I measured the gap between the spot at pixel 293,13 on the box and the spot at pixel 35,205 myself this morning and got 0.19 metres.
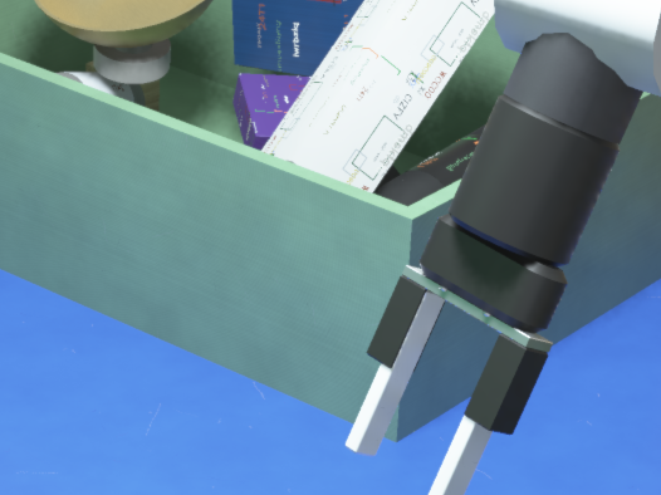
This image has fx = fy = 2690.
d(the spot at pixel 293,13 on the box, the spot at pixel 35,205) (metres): 0.19
